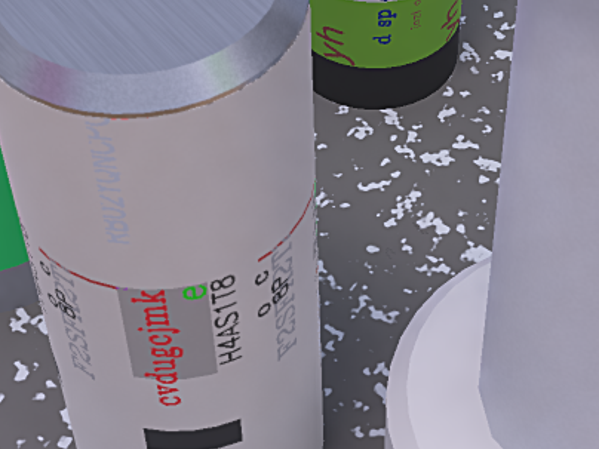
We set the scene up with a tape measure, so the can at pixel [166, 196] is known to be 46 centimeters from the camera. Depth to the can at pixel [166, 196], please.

The depth is 46 centimeters.

